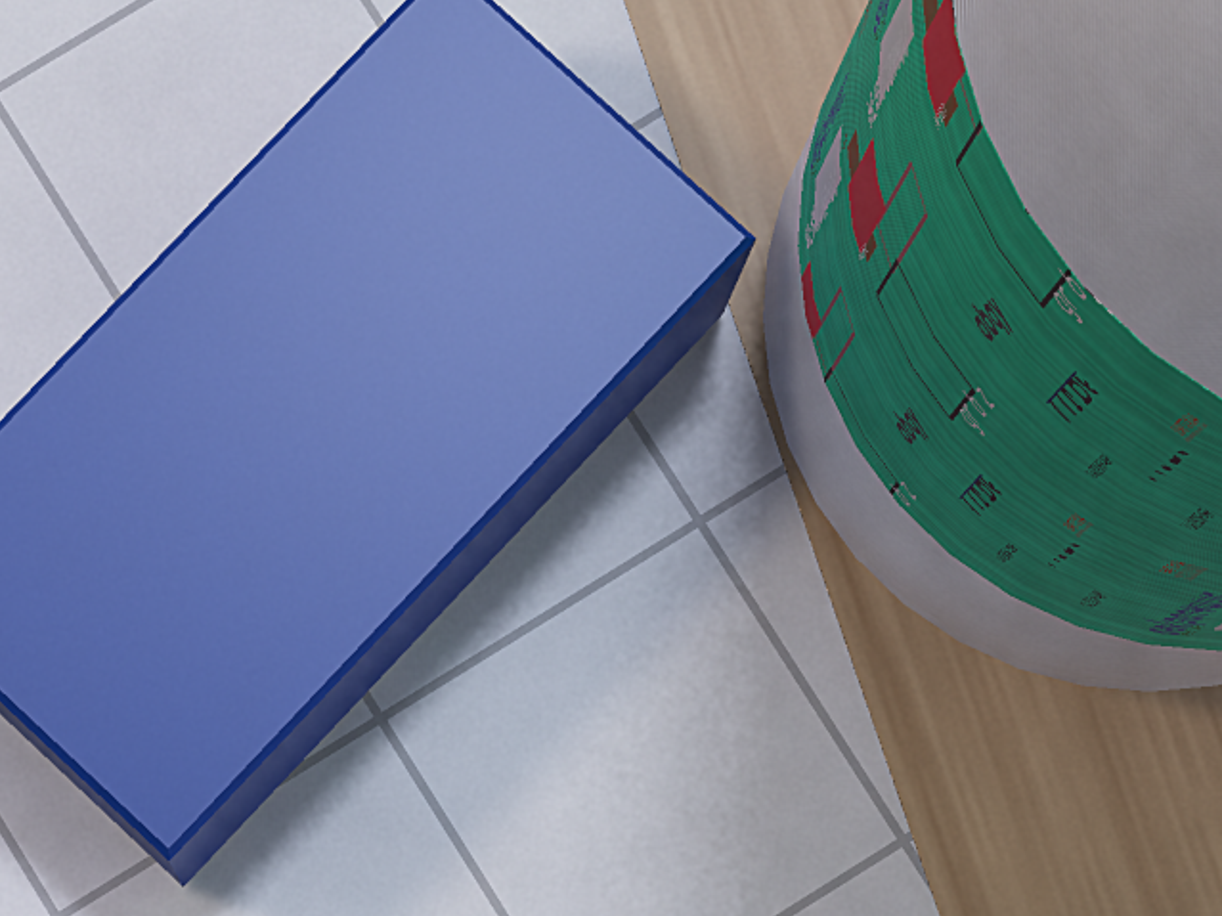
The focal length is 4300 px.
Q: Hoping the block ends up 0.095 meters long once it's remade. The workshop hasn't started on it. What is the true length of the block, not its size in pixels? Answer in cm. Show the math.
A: Depth: about 46.0 cm
Edge pixels: (19, 729), (608, 105)
Apparent span = sqrt((608 - 19)^2 + (729 - 105)^2) = 858 px
Actual span = depth * apparent span / focal length = 46.0 * 858 / 4300 = 9.2 cm
